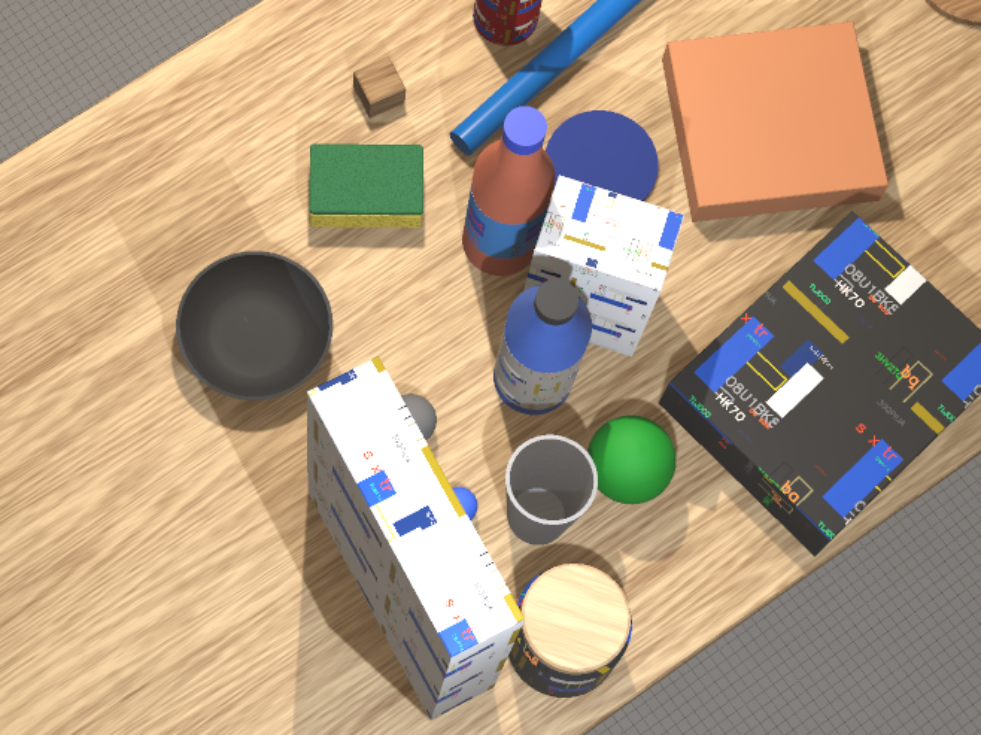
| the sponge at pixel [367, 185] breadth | 0.09 m |
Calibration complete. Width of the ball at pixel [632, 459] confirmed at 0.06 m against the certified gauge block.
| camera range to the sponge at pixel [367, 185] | 1.86 m |
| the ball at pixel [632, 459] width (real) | 0.06 m |
